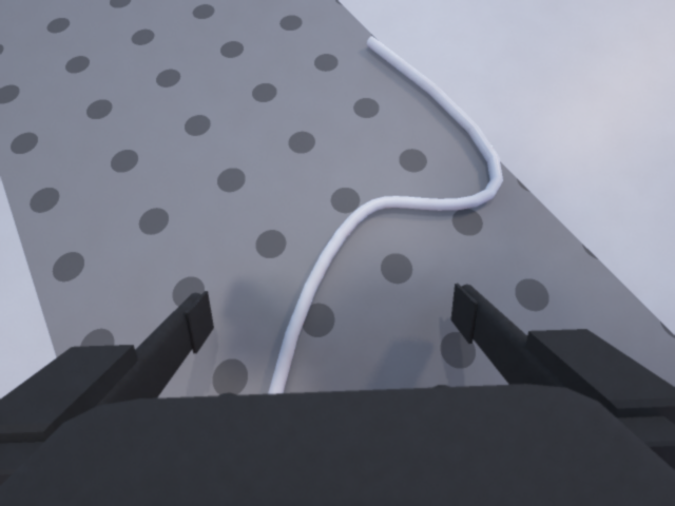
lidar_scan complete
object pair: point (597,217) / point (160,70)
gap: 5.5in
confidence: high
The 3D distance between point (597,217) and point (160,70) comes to 5.5in.
